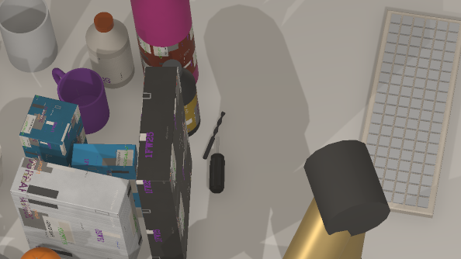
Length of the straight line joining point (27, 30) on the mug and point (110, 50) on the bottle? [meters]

0.21 m

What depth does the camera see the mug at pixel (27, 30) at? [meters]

2.92 m

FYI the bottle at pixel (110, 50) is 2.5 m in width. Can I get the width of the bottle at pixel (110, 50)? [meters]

Roughly 0.06 m. The 2.5 m figure must have the wrong number or unit.

